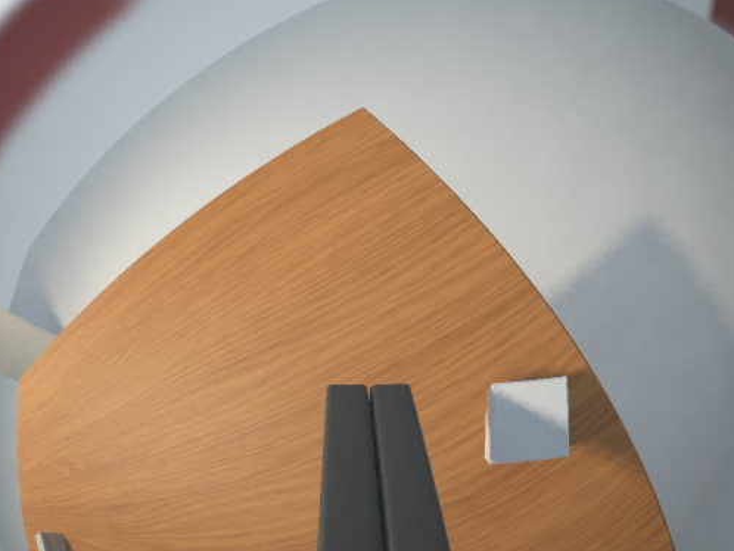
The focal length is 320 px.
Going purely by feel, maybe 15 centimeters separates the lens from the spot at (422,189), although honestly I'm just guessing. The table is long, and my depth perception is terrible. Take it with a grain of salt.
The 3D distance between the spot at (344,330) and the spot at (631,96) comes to 161.9 centimeters.
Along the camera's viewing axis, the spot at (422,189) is 19.9 centimeters out.
